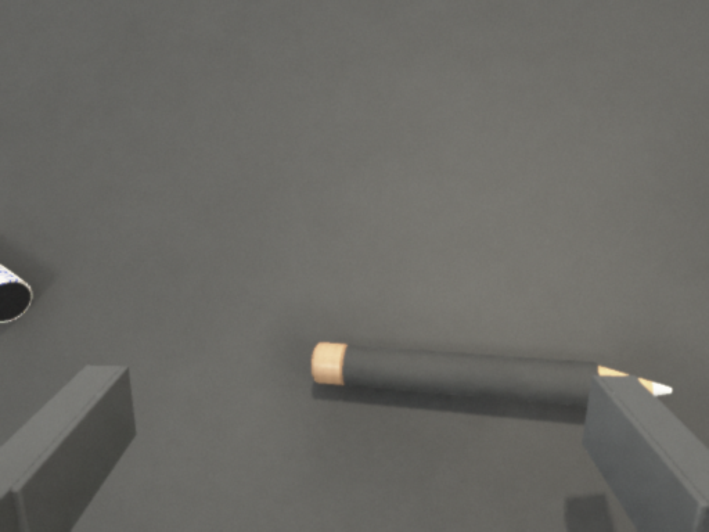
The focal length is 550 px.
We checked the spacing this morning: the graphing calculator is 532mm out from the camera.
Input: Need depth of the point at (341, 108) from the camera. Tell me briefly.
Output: It's roughly 248mm from the lens.
